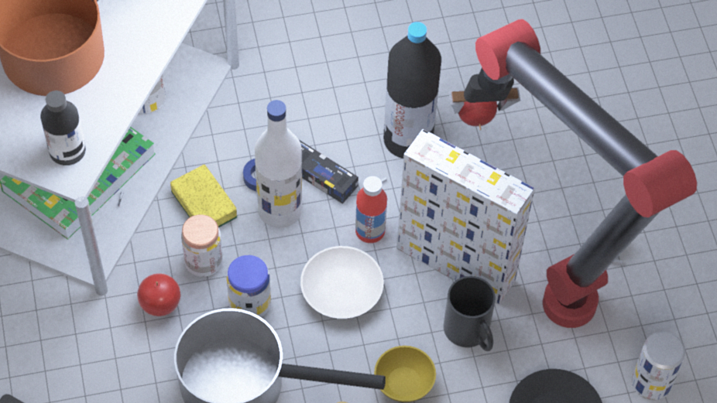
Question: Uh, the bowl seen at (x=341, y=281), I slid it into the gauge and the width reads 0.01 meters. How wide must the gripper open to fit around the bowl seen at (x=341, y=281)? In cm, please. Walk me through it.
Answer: 0.01 meters can't be right, so I'll go by the picture.
Distance from the camera ≈ 282.6 cm
Edge pixels: (300, 282), (382, 282)
Size in pixels = 382 − 300 = 82 px
Focal length ≈ 1700 px
Physical size = distance from the camera × size in pixels ÷ focal length = 282.6 × 82 ÷ 1700 = 13.6 cm
